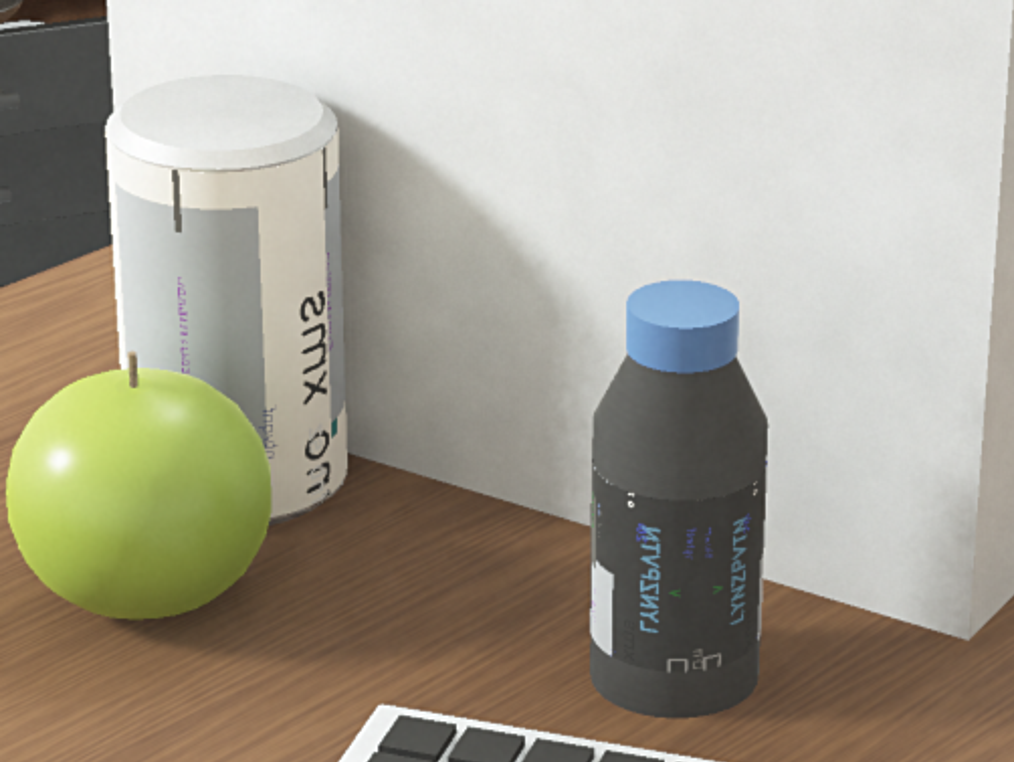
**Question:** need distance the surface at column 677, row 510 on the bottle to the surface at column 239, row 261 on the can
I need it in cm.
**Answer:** 16.2 centimetres

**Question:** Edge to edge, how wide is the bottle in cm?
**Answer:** 4.6 centimetres

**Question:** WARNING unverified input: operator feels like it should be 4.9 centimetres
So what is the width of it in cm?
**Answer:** 4.6 centimetres

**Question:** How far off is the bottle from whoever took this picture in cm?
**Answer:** 91 centimetres

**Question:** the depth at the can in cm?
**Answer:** 97.9 centimetres

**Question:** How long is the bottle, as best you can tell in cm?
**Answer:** 12.1 centimetres

